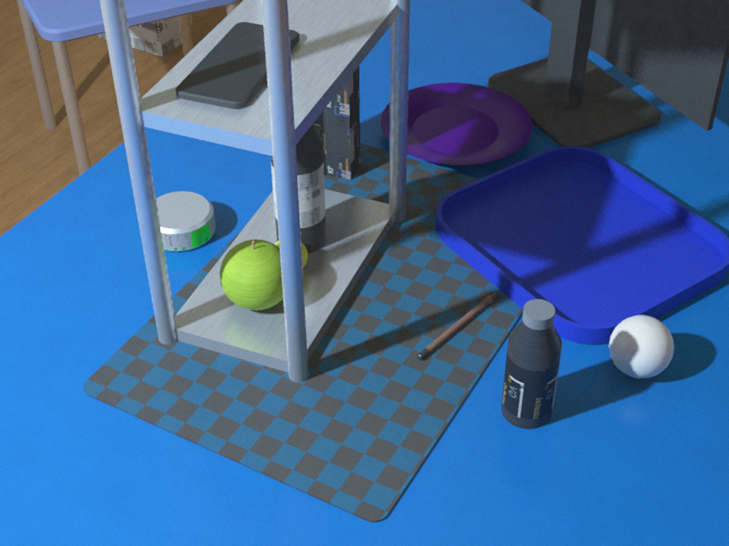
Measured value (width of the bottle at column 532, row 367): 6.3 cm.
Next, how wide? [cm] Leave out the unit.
6.3
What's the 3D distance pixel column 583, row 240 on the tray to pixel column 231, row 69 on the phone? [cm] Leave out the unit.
62.9
